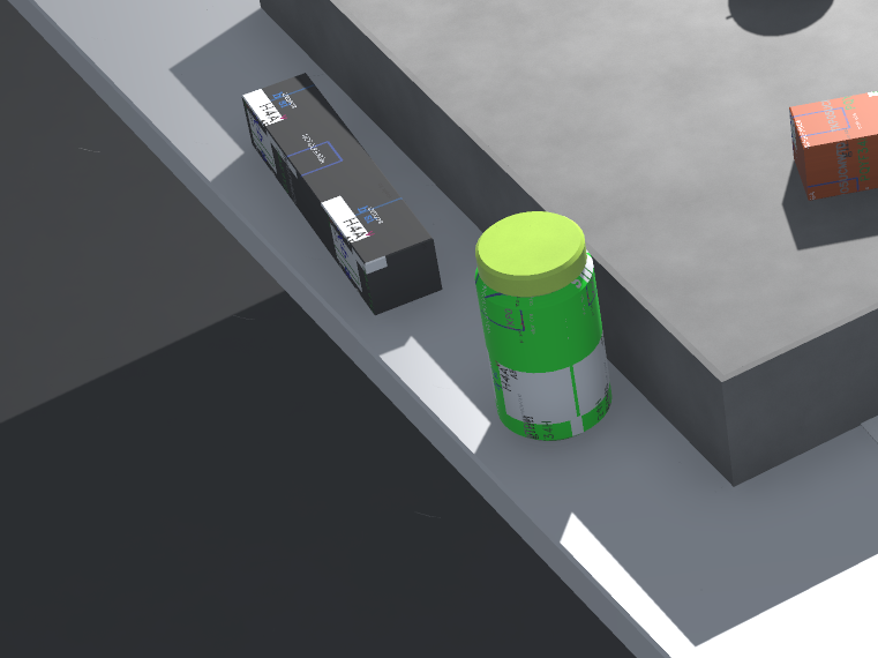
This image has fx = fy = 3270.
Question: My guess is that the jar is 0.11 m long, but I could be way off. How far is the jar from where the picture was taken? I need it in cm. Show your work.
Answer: True span ≈ 12.9 cm
Opposite edges: (524, 212), (561, 439)
Apparent span = √((561 - 524)² + (439 - 212)²) = 230 px
Depth = focal length × true span / apparent span = 3270 × 12.9 / 230 = 183.4 cm
